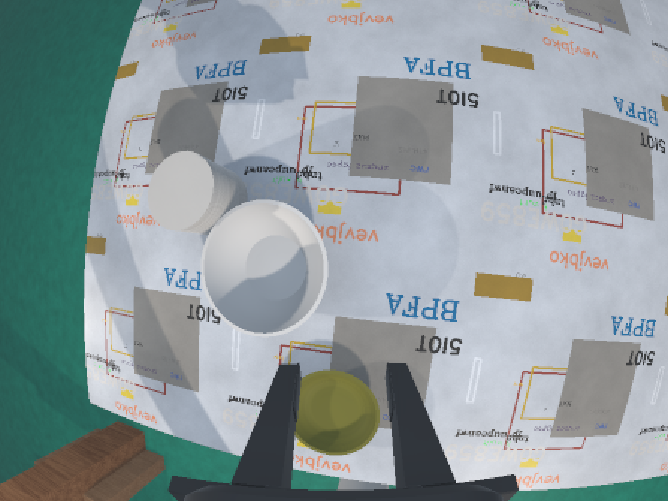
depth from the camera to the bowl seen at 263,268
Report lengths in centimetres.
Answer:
29.1 centimeters
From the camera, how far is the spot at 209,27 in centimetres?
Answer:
31.6 centimeters
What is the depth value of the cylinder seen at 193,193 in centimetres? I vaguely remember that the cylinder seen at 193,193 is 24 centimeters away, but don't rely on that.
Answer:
24.3 centimeters
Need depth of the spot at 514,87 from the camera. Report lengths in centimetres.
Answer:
26.4 centimeters
